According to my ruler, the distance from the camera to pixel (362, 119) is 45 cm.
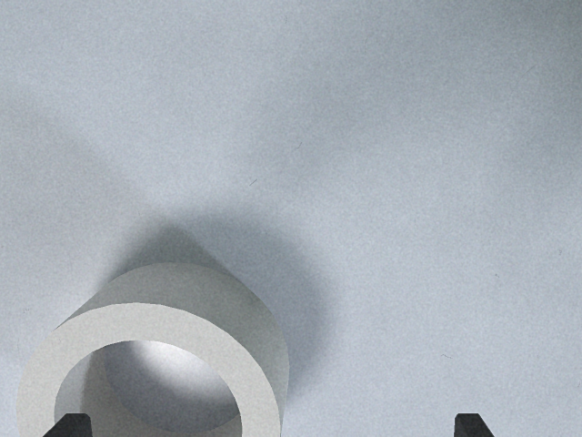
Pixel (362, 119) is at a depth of 45 cm.
